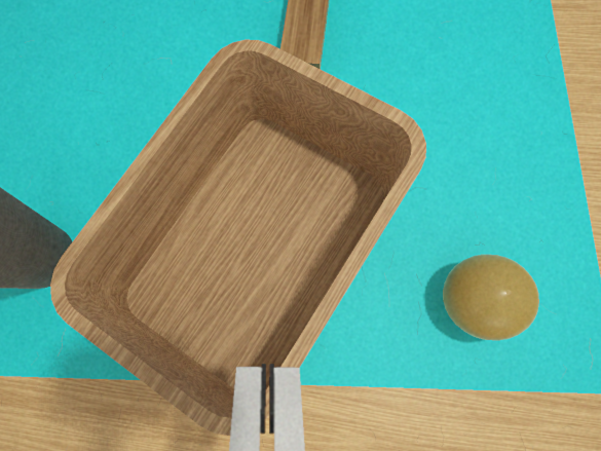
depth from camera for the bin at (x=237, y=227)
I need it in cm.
30.3
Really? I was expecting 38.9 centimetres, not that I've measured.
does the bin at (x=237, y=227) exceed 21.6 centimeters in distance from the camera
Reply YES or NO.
YES
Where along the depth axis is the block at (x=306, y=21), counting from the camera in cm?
32.3
